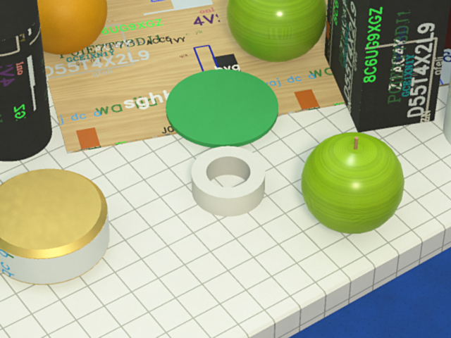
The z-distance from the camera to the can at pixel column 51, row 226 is 38.4 inches.
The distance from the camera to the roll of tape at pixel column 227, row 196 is 40.3 inches.
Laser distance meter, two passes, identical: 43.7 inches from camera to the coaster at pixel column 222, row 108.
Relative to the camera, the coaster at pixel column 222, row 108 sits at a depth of 43.7 inches.
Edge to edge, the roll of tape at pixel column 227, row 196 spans 2 inches.
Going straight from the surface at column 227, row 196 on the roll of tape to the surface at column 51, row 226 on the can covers 5 inches.
